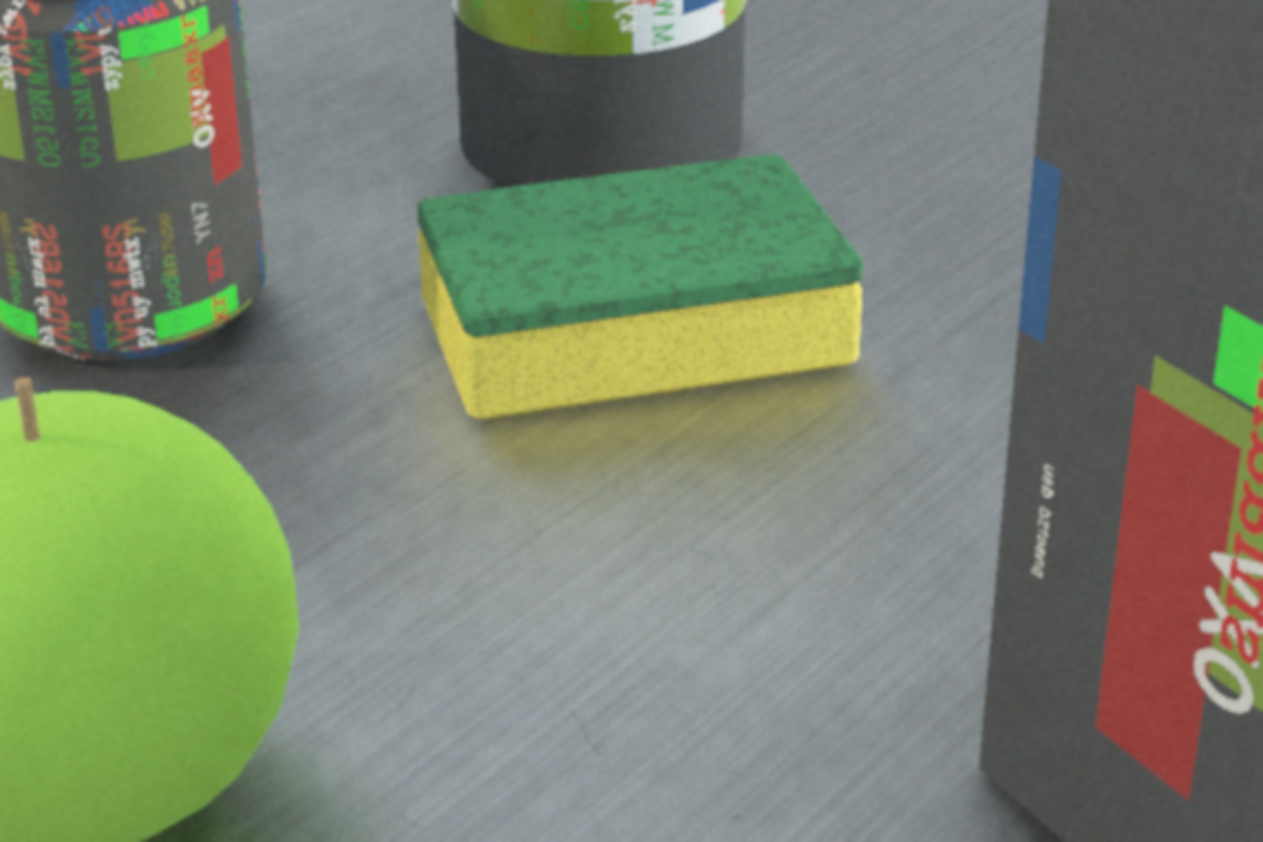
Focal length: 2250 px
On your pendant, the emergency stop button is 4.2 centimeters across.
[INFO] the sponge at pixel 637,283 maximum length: 9.6 centimeters
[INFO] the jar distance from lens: 47.2 centimeters
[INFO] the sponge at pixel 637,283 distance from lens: 47.9 centimeters
